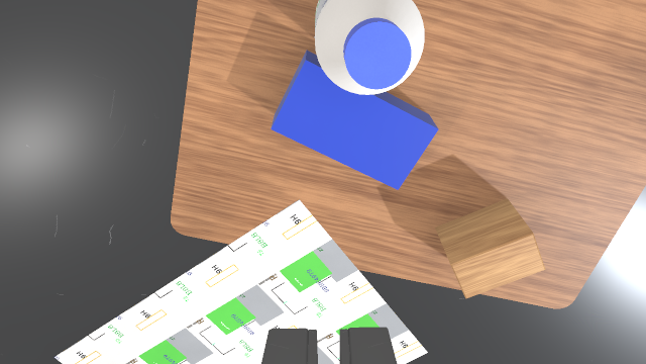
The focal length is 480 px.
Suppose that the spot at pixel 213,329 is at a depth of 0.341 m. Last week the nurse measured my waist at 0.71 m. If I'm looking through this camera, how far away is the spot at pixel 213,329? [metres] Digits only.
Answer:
0.341
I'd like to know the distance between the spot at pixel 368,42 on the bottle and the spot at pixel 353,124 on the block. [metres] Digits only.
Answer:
0.088
